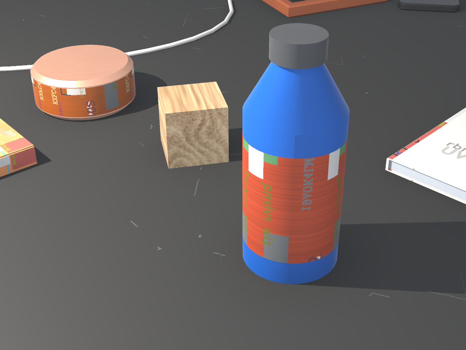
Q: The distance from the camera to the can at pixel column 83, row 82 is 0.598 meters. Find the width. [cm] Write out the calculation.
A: Depth = 59.8 cm (your figure)
Endpoints: (32, 86), (134, 78)
Size in the image = sqrt((134 - 32)^2 + (86 - 78)^2) = 102 px
Focal length ≈ 730 px
Real size = depth * size in the image / focal length = 59.8 * 102 / 730 = 8.4 cm
